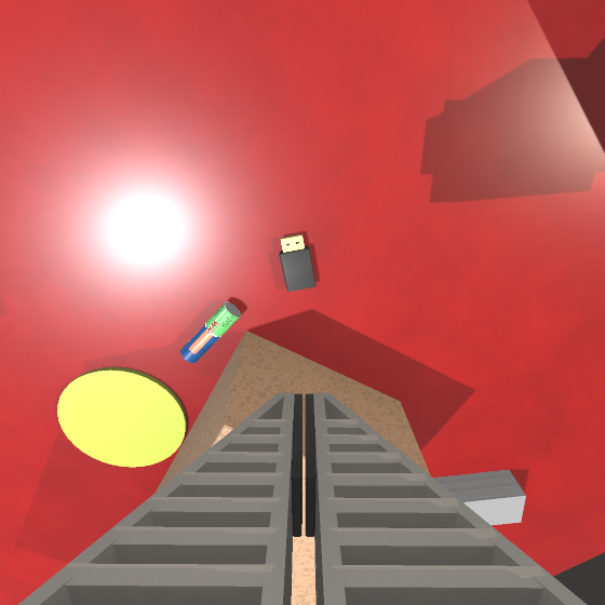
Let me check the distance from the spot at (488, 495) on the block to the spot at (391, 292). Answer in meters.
0.203 m
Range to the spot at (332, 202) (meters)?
0.231 m
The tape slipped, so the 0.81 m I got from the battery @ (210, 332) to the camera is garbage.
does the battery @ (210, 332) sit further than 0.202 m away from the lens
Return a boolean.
true
